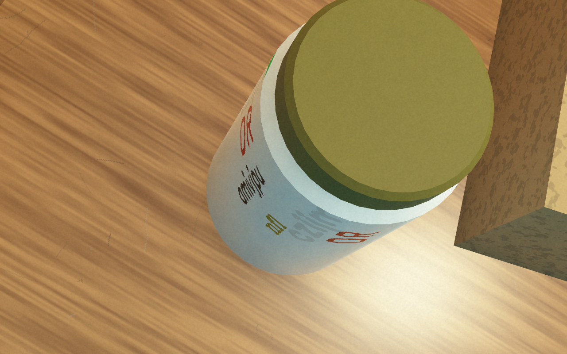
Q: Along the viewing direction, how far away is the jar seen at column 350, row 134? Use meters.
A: Around 0.239 metres
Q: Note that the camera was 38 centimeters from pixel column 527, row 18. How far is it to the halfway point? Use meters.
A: 0.19 metres
